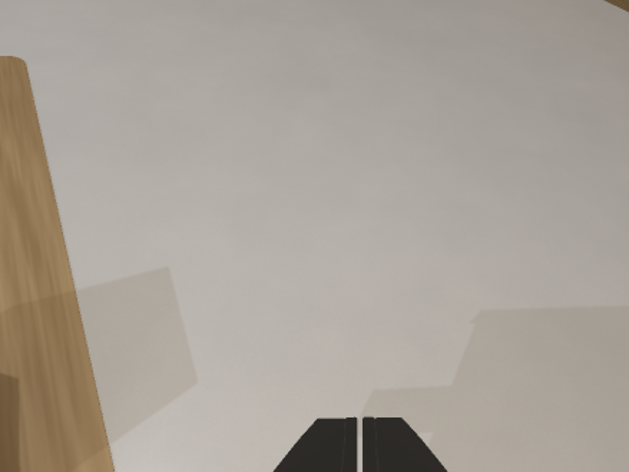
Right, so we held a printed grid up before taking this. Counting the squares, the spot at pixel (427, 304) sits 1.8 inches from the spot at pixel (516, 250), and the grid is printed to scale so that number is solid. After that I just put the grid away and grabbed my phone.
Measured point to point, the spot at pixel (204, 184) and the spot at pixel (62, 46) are 4.8 inches apart.
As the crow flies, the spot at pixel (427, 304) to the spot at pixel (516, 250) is 1.8 inches.
